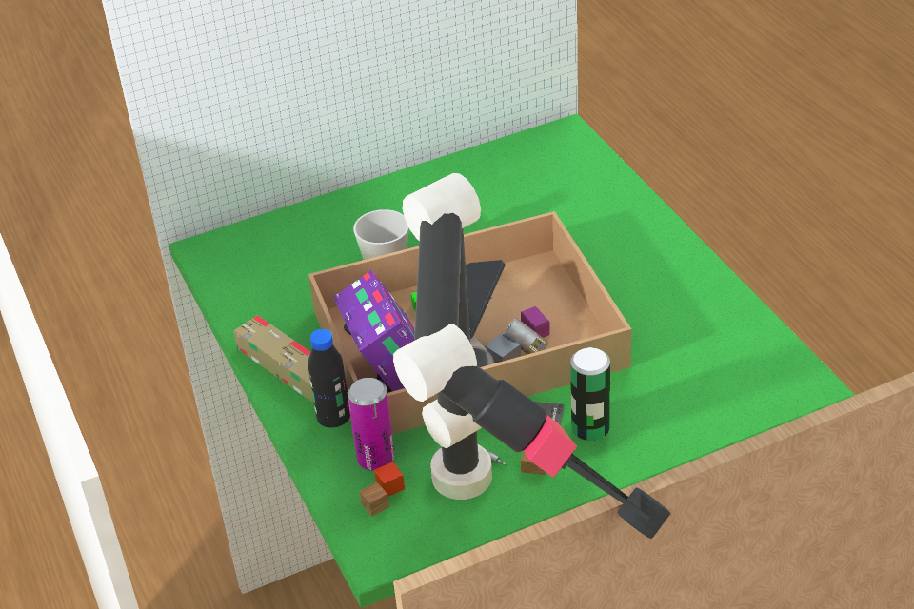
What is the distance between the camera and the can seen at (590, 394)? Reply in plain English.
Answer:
Approximately 2.09 m.
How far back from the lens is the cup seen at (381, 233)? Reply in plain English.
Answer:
2.47 m from the camera.
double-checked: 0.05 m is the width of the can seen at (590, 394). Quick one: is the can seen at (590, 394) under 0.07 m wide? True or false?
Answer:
True.
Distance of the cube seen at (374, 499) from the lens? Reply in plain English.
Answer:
2.01 m from the camera.
